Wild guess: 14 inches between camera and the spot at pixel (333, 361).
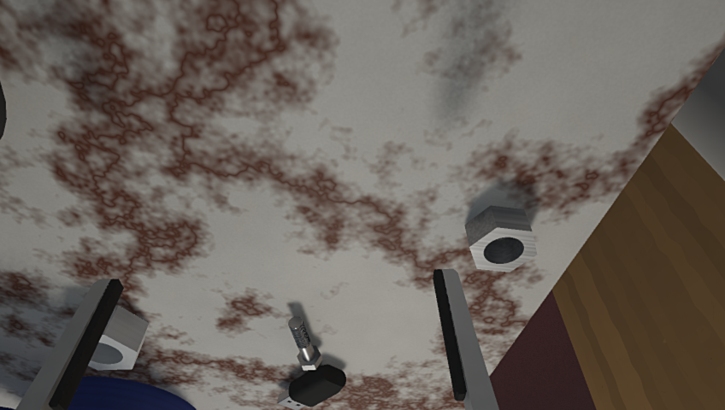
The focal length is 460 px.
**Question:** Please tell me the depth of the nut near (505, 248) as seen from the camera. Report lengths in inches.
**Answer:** around 6 inches

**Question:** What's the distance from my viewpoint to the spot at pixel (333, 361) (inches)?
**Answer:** around 8.2 inches

